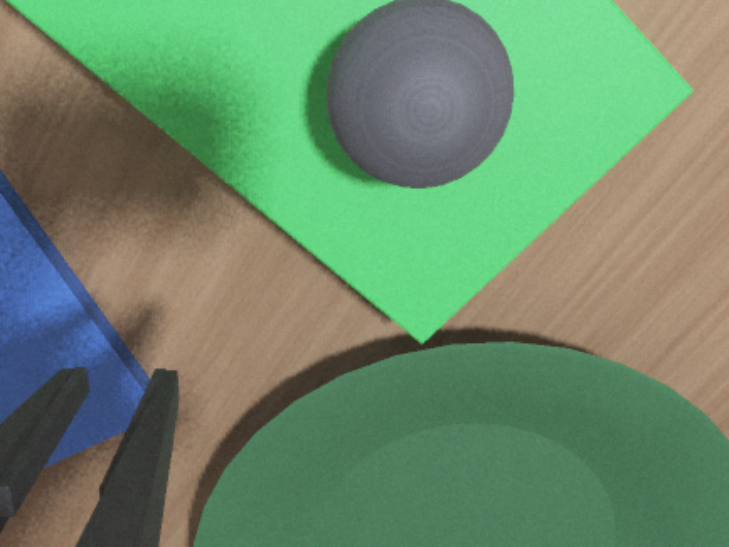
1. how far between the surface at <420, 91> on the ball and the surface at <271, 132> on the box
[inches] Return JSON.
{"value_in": 2.1}
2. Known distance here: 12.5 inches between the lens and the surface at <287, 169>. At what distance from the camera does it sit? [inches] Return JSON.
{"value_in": 12.5}
